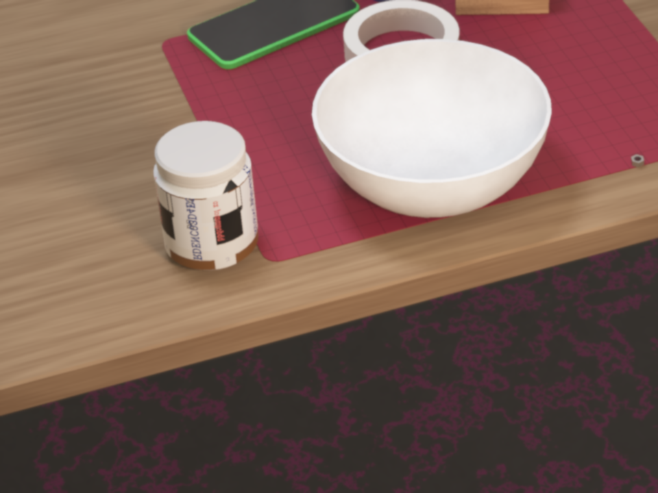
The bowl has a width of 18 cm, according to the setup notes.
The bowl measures 18 cm across.
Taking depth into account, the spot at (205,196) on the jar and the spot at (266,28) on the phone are 32 cm apart.
